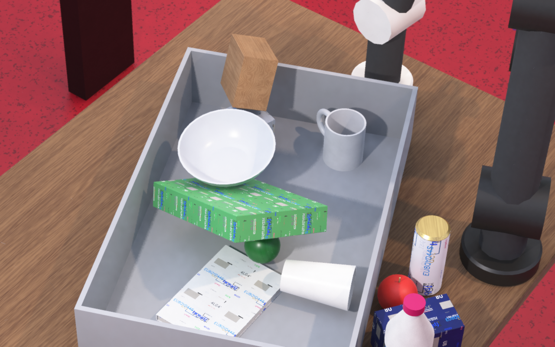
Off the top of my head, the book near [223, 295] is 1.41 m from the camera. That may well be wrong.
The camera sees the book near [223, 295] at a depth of 2.16 m.
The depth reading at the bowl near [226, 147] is 2.28 m.
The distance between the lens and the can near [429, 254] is 2.12 m.
